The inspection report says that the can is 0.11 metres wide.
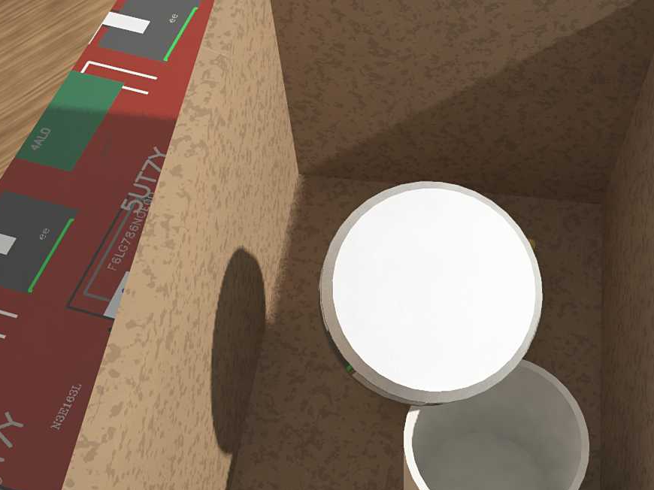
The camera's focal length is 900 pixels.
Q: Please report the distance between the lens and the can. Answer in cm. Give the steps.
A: True size = 11.0 cm (from the question)
Opposite edges: (317, 293), (541, 293)
Size in pixels = 541 - 317 = 224 px
Depth = focal length * true size / size in pixels = 900 * 11.0 / 224 = 44.2 cm
